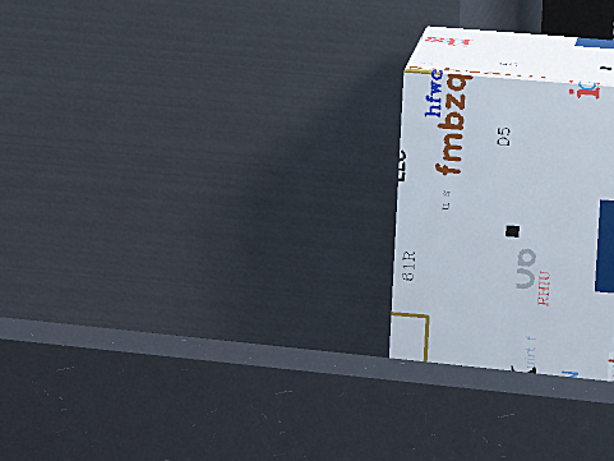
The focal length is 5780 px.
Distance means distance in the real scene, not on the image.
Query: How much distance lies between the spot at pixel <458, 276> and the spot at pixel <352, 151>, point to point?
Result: 0.1 metres
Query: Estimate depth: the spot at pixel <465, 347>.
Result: 1.87 metres
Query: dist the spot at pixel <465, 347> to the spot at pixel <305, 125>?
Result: 0.12 metres
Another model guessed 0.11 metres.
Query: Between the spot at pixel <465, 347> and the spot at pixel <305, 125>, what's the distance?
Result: 0.12 metres
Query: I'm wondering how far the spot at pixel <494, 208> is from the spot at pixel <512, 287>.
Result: 0.03 metres
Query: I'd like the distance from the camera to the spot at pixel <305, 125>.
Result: 1.94 metres
